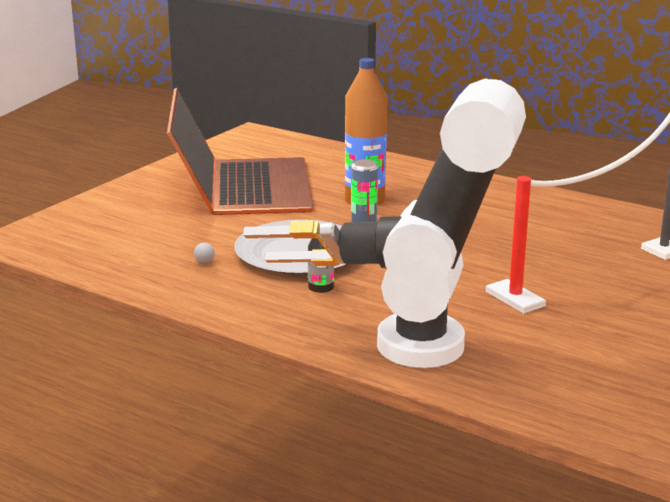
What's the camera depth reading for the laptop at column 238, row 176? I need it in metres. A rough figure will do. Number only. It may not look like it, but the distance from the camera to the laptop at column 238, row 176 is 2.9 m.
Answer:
2.9
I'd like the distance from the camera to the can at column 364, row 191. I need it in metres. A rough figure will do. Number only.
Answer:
2.6
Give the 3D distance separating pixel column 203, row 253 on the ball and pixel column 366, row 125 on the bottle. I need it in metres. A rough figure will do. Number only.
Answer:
0.5
